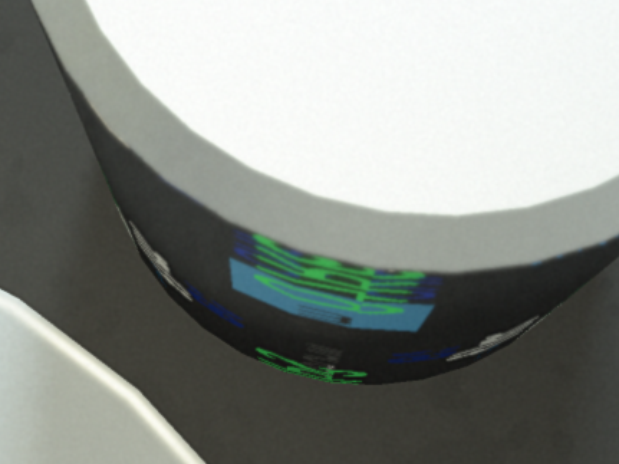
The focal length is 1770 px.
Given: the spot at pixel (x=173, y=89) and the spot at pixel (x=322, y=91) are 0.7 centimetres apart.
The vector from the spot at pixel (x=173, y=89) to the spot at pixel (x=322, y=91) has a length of 0.7 centimetres.
